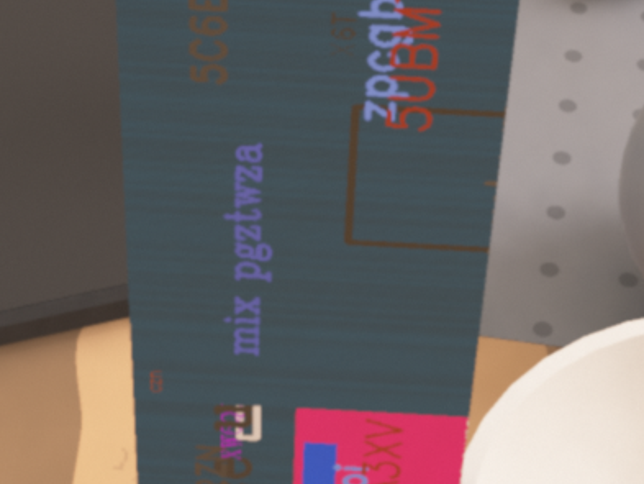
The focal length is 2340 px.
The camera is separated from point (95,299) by 409mm.
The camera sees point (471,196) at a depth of 246mm.
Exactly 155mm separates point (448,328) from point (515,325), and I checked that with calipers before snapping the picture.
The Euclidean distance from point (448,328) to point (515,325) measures 155mm.
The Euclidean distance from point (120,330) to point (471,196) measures 175mm.
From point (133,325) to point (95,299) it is 144mm.
